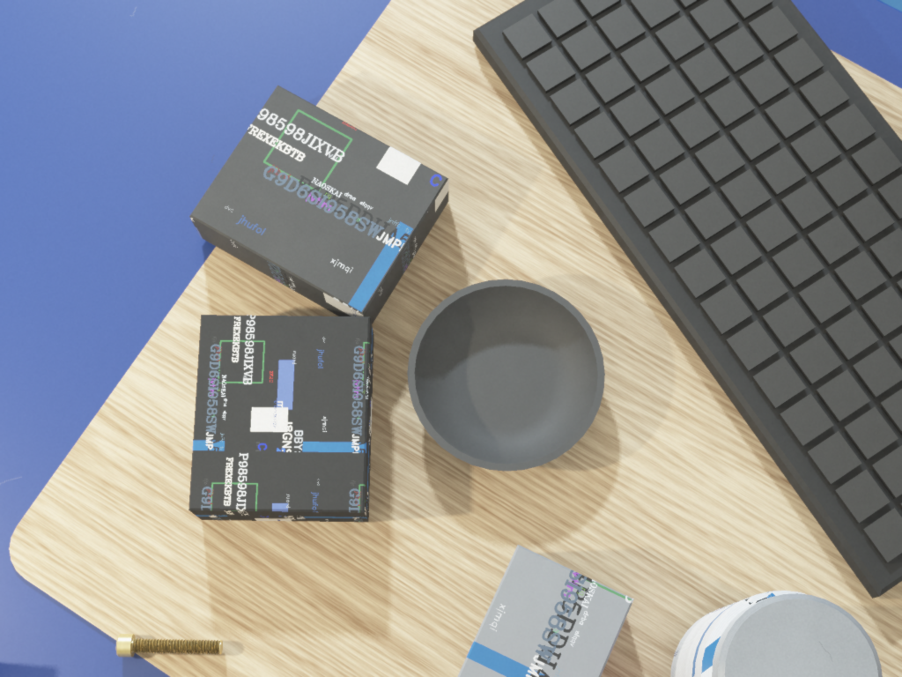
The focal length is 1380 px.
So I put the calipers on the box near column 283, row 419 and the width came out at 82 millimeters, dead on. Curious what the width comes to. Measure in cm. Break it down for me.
Actual size ≈ 8.2 cm, as given
There's nothing to calculate: the width is 8.2 cm.
